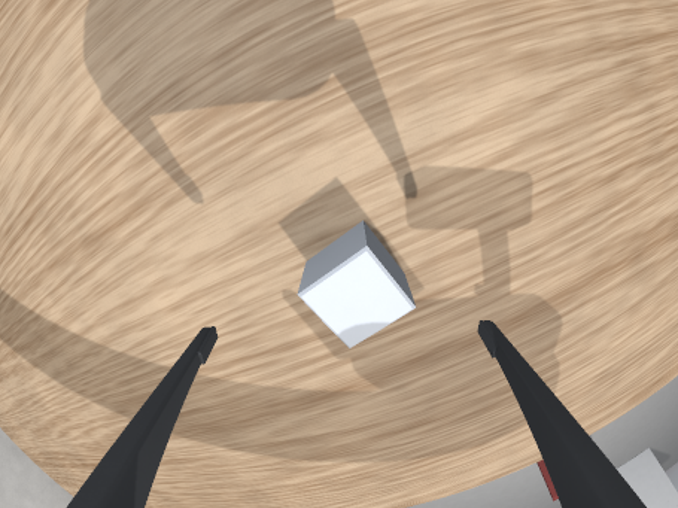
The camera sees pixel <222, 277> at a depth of 18.1cm.
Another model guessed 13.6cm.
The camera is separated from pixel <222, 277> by 18.1cm.
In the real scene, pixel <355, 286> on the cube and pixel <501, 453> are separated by 24.6cm, point to point.
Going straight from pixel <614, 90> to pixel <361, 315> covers 19cm.
